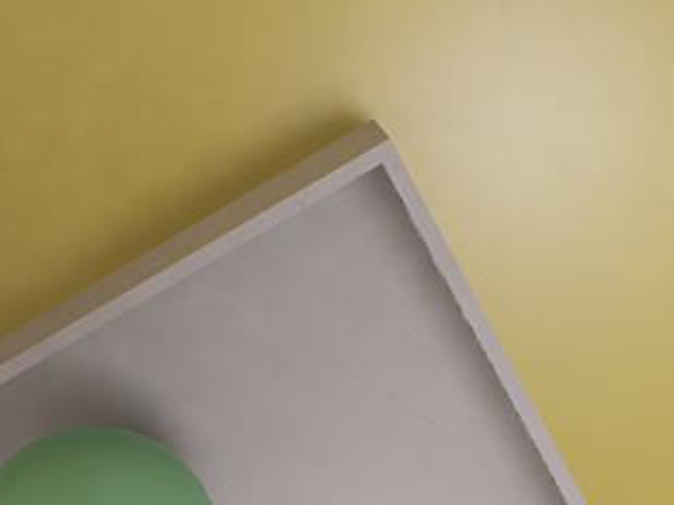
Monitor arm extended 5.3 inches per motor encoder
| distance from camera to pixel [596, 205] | 8.9 inches |
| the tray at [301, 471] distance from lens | 9.2 inches |
